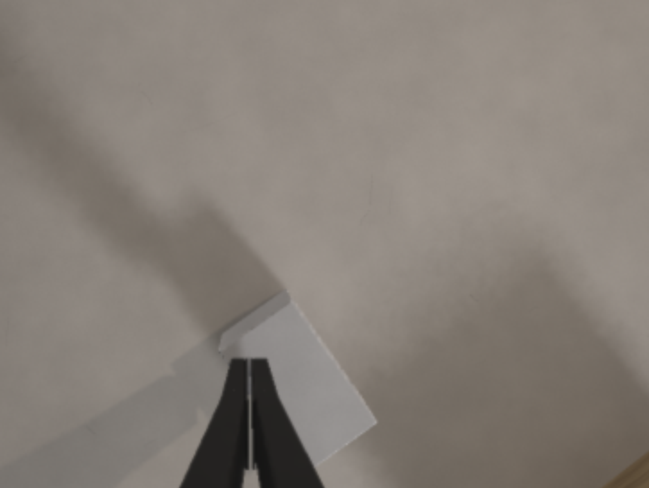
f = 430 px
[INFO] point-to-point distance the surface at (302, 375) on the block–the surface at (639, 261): 16.1 cm.
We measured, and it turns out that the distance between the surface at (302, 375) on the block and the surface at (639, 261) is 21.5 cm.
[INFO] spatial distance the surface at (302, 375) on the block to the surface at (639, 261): 21.5 cm.
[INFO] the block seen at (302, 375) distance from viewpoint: 22.5 cm.
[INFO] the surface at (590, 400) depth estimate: 29.3 cm.
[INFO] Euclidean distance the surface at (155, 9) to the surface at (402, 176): 17.7 cm.
